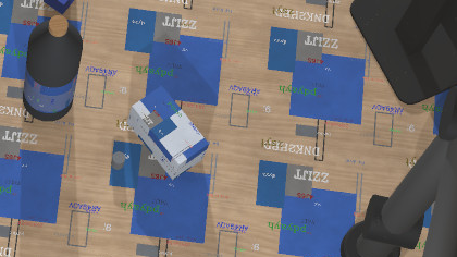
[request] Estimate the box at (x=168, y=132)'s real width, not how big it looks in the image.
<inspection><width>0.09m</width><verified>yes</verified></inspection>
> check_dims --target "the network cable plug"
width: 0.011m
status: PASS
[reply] 0.09m
